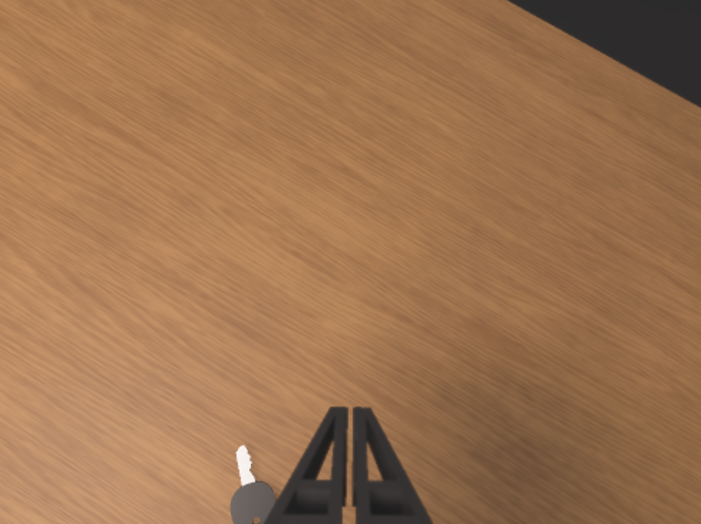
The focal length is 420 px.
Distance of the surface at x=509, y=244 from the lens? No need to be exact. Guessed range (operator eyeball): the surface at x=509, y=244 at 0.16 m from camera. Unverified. approximately 0.33 m
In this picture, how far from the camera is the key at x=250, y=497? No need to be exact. approximately 0.24 m
